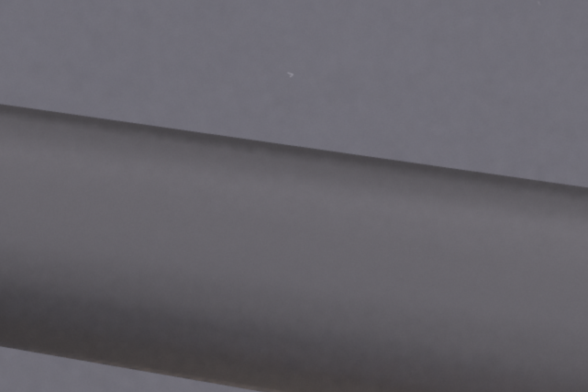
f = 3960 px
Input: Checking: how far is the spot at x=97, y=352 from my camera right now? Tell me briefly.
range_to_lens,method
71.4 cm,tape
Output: 71.4 cm.
